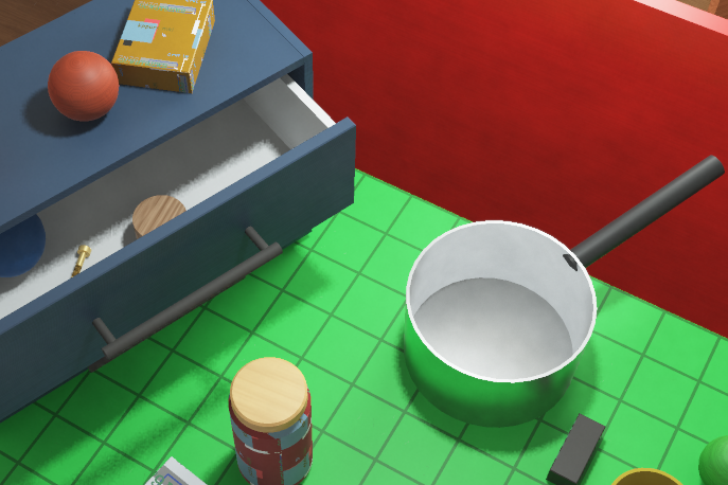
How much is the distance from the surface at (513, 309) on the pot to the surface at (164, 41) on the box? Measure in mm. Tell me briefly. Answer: Somewhere around 432 mm.
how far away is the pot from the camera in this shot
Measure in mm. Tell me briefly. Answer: Depth: 1161 mm.
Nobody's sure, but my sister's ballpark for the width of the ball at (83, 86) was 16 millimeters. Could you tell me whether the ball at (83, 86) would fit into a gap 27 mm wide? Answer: nope
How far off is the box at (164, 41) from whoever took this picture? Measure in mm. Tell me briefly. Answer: 988 mm from the camera.
